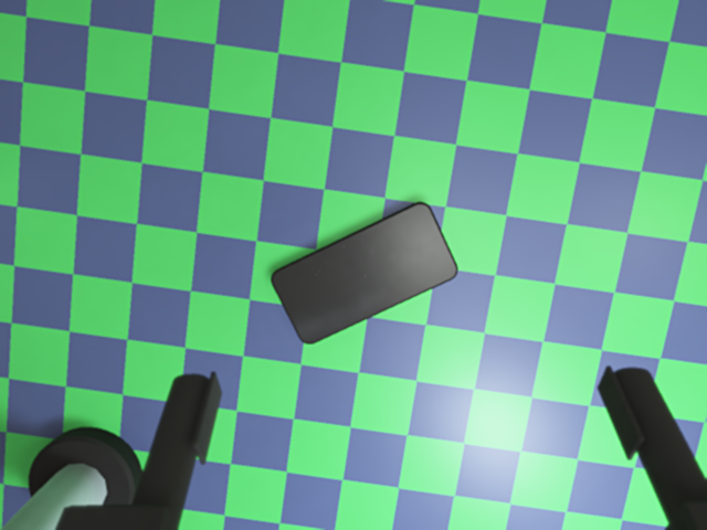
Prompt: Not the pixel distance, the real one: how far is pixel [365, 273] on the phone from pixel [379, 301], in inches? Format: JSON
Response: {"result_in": 1}

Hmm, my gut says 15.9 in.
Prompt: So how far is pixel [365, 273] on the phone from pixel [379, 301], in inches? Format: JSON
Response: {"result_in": 1}

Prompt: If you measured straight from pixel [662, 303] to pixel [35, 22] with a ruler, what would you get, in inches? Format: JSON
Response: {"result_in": 21.3}

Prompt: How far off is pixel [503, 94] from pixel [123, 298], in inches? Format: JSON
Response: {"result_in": 13.6}

